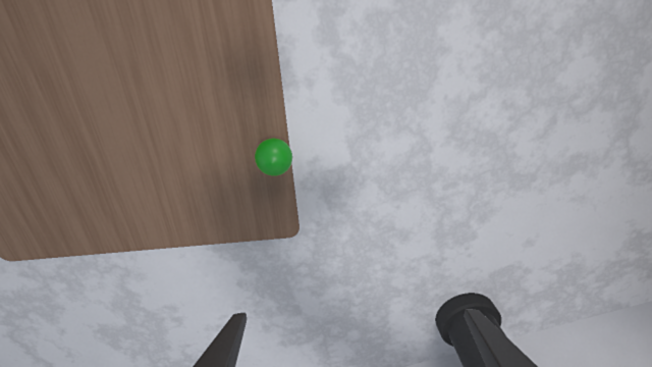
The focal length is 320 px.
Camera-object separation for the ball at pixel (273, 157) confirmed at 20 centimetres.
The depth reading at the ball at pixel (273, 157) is 20 centimetres.
